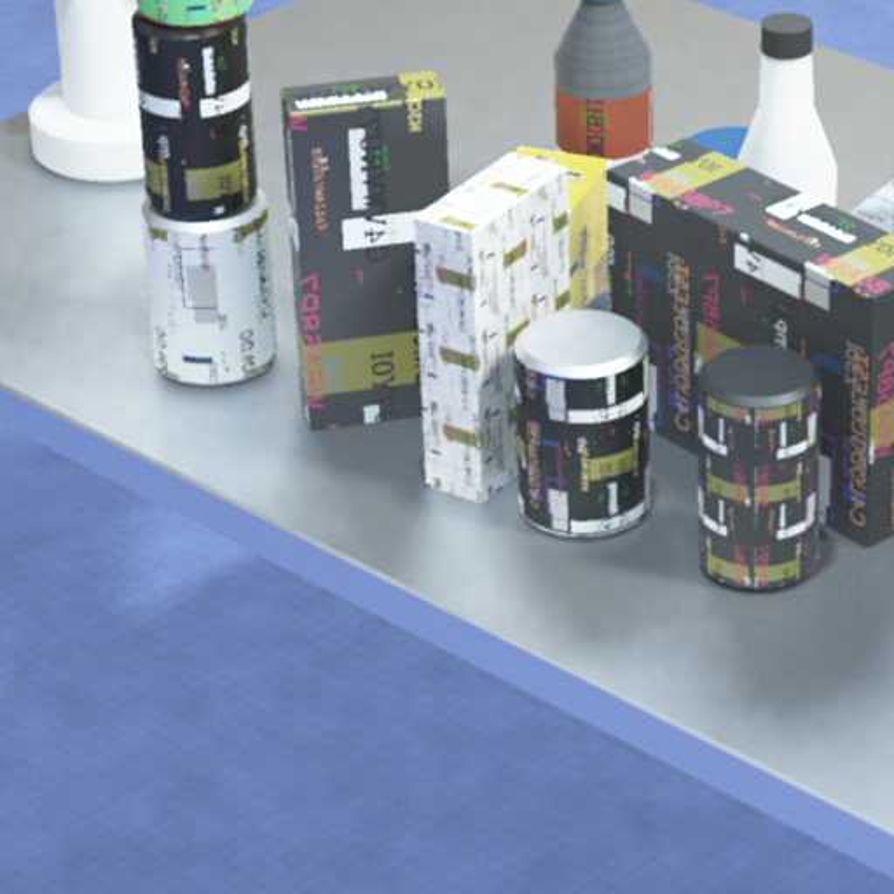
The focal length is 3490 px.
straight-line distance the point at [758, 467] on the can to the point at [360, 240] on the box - 0.3 meters
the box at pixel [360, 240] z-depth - 2.01 meters
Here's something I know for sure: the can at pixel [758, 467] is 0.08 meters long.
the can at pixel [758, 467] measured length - 0.08 meters
